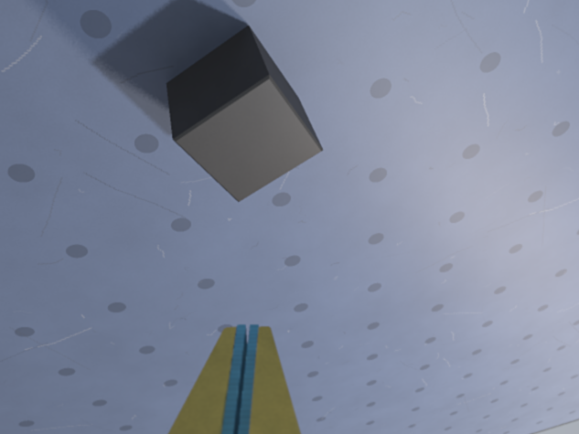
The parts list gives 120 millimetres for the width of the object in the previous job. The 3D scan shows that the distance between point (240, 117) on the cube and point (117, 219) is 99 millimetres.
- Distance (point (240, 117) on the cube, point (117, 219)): 99 millimetres.
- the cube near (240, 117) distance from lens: 151 millimetres.
